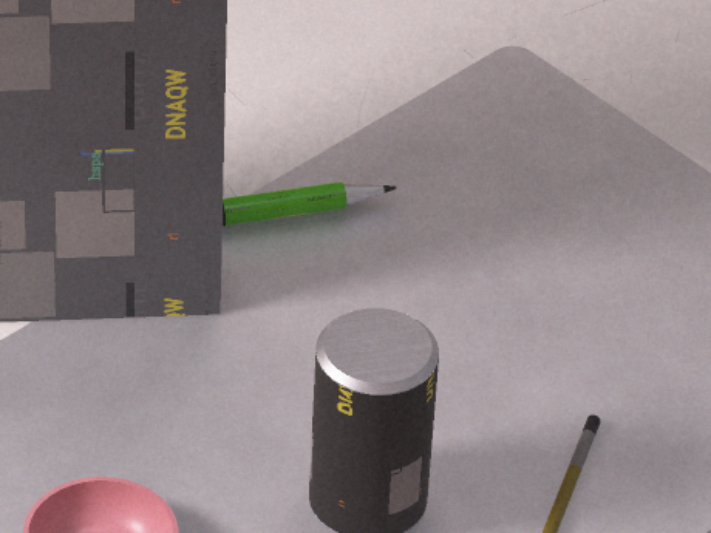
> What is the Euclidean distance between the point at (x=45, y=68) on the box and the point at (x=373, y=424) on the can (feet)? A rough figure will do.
about 1ft
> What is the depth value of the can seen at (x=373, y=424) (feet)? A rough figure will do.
about 6ft
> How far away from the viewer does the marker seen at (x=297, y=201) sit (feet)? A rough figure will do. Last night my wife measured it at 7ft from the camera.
7ft
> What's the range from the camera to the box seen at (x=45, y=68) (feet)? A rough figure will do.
about 6ft
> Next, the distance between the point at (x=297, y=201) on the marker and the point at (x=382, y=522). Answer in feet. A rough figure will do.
about 1ft
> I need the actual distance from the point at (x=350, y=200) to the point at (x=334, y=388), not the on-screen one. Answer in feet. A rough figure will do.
about 1ft
